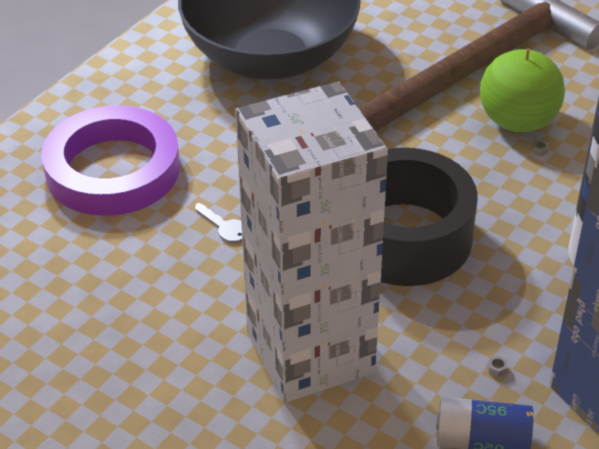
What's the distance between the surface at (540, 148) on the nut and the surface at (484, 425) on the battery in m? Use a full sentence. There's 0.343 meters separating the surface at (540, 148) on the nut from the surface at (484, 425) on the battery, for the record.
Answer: The vector from the surface at (540, 148) on the nut to the surface at (484, 425) on the battery has a length of 0.343 meters.
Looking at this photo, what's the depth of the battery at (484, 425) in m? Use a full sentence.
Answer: The distance from the camera to the battery at (484, 425) is 0.896 meters.
